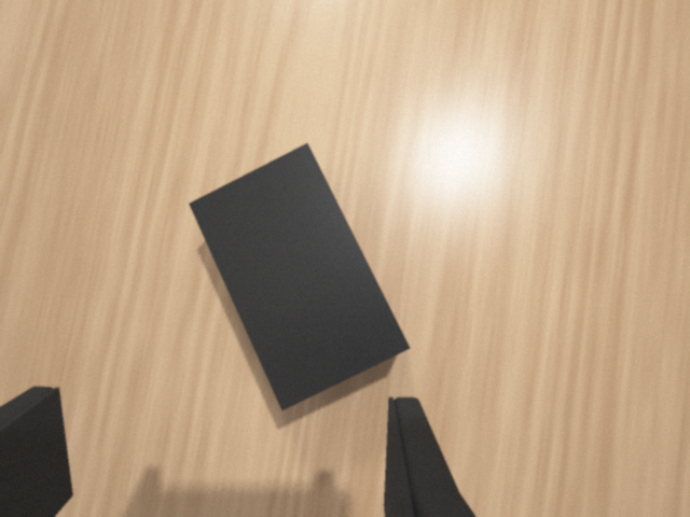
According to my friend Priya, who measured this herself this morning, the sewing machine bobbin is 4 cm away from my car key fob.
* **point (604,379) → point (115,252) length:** 23 cm
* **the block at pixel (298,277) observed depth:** 16 cm
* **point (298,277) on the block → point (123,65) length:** 15 cm
